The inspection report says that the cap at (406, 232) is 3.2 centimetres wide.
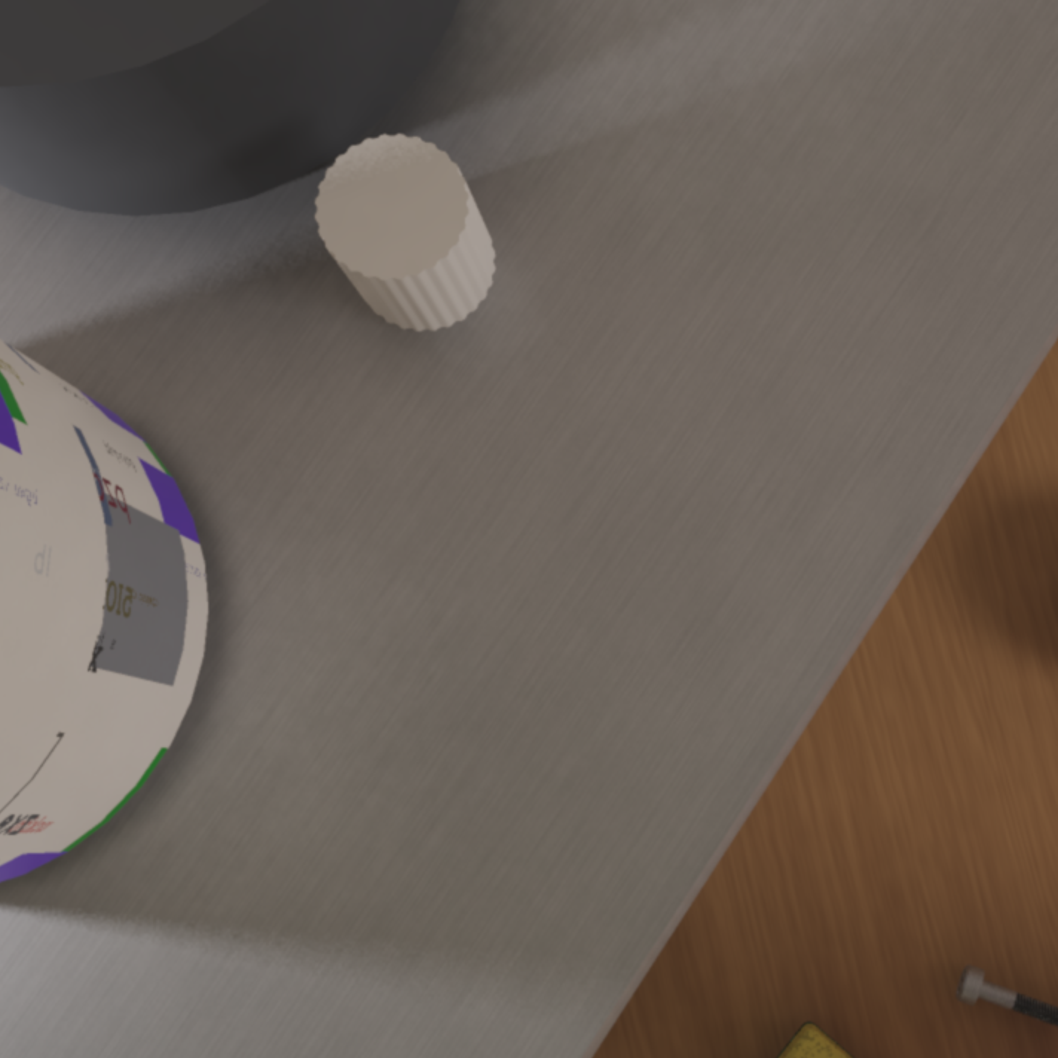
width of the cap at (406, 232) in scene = 3.2 centimetres
